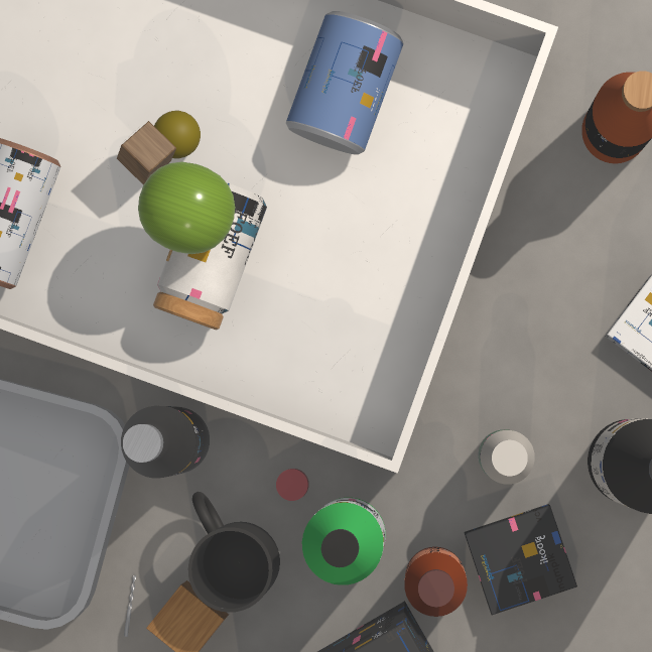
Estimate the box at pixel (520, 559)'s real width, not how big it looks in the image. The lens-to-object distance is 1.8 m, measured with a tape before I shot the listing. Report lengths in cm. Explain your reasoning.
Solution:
Distance from the camera: about 180.0 cm (your figure)
Endpoints: (477, 573), (562, 545)
Size in pixels = sqrt((562 - 477)^2 + (573 - 545)^2) = 89 px
Focal length: about 2060 px
True size = distance from the camera * size in pixels / focal length = 180.0 * 89 / 2060 = 7.8 cm
